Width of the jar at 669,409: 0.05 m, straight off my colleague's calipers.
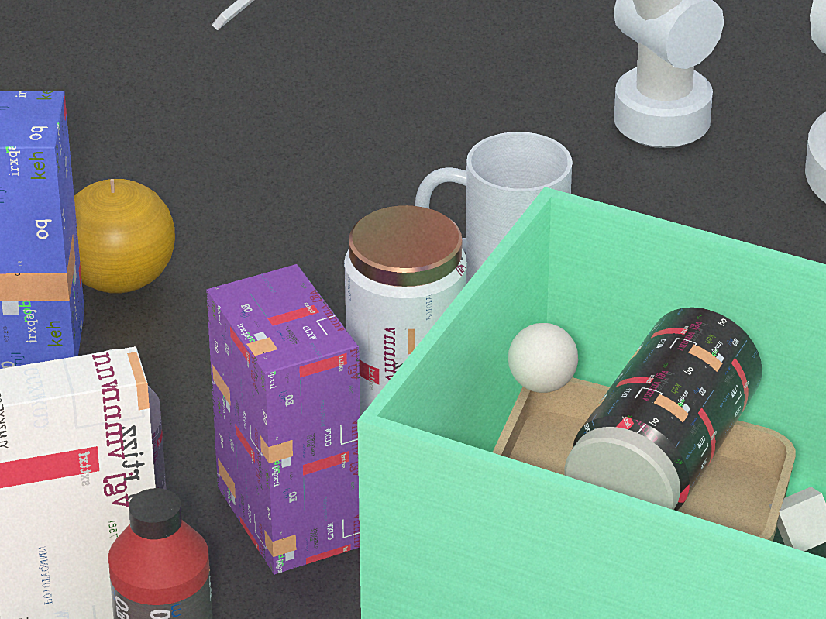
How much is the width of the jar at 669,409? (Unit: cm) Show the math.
Physical size = 5.0 cm (given)
Answer: 5.0 cm
